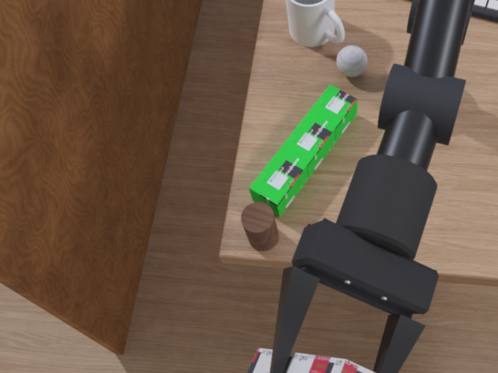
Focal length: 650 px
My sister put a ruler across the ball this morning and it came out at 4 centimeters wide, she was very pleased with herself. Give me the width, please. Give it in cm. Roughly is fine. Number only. 4
